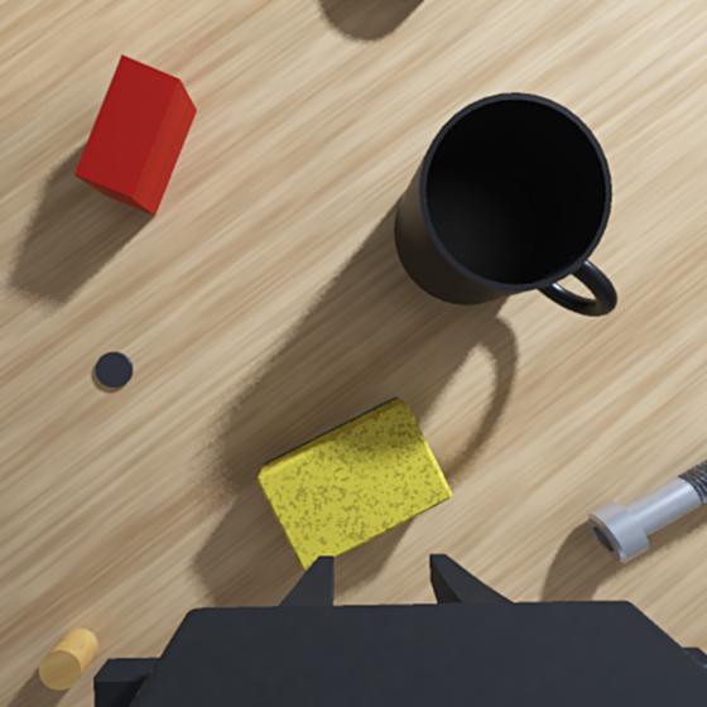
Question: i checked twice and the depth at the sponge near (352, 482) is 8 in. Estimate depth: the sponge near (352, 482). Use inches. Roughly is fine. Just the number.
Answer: 8

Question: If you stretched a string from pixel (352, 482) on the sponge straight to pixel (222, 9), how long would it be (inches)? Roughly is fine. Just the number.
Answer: 9

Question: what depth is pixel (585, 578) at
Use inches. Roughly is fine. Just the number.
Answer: 9

